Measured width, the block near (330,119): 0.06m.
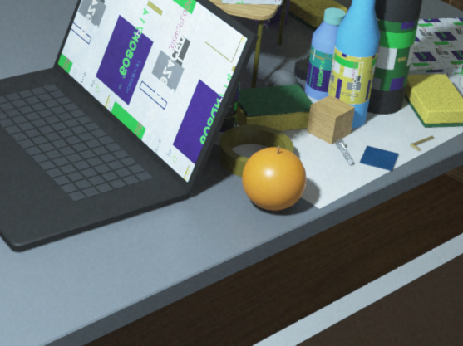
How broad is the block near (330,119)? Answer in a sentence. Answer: The physical width of the block near (330,119) comes out to 0.06m.
